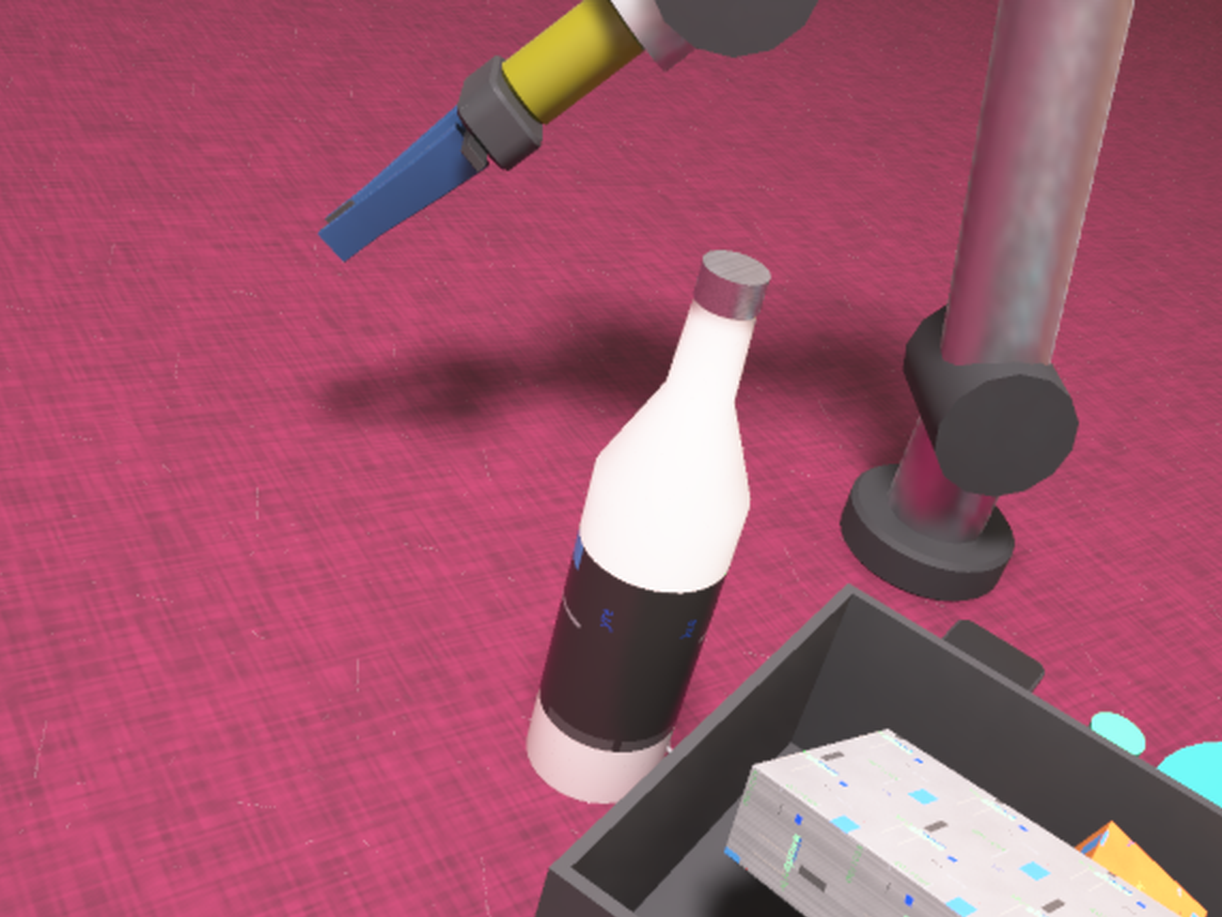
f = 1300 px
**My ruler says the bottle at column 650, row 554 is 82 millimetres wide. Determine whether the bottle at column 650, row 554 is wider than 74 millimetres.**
Yes.

